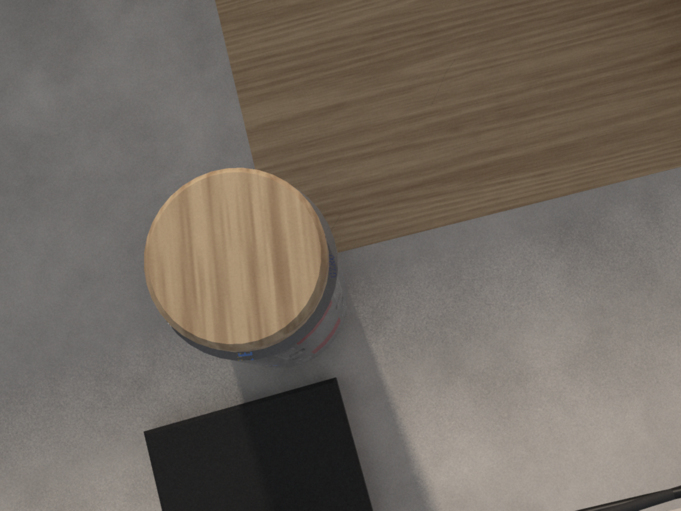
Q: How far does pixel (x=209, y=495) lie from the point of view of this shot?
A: 38.1cm.
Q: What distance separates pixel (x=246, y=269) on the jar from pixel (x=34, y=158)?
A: 21.1cm.
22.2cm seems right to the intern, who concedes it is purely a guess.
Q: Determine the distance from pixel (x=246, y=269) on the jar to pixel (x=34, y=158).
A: 21.1cm.
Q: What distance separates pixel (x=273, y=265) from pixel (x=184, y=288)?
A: 3cm.
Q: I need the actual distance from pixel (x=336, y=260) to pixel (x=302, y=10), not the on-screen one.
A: 19.7cm.
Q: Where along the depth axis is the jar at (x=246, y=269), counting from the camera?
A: 26.5cm.
